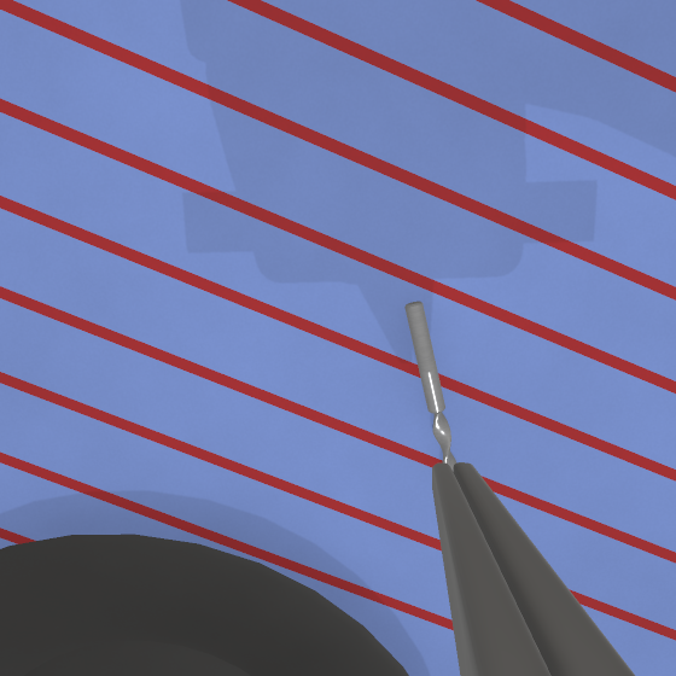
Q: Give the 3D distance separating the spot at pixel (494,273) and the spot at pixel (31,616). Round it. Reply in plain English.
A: The direct distance between the spot at pixel (494,273) and the spot at pixel (31,616) works out to 17 cm.
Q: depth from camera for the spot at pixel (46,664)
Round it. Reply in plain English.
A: In camera coordinates, the spot at pixel (46,664) has a depth of 17 cm.
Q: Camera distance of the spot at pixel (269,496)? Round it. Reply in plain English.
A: The camera sees the spot at pixel (269,496) at a depth of 16 cm.
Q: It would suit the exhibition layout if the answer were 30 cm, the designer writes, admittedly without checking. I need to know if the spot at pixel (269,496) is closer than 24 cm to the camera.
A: yes
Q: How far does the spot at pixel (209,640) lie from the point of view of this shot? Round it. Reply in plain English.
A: The distance between the lens and the spot at pixel (209,640) is 16 cm.
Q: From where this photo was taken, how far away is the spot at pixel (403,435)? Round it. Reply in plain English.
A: The distance from the camera to the spot at pixel (403,435) is 16 cm.
